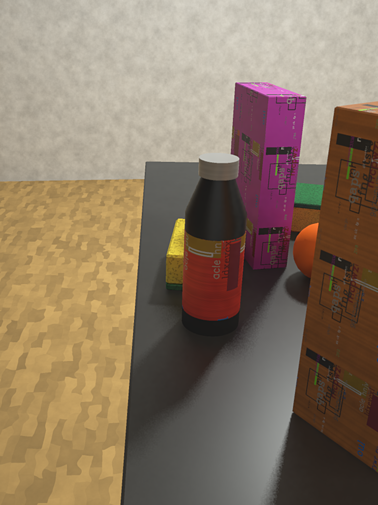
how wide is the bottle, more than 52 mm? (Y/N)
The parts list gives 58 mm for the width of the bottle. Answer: Y
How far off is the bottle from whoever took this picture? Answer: approximately 508 mm
